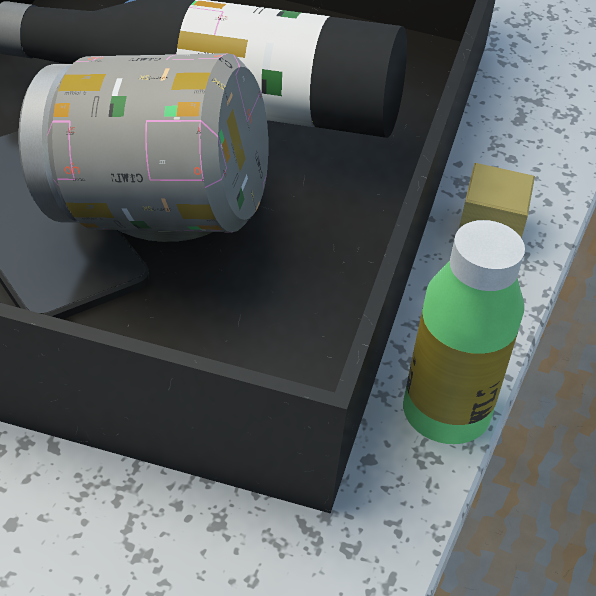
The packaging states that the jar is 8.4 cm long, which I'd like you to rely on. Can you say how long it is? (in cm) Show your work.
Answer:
True size = 8.4 cm (as stated)
So the length is 8.4 cm.
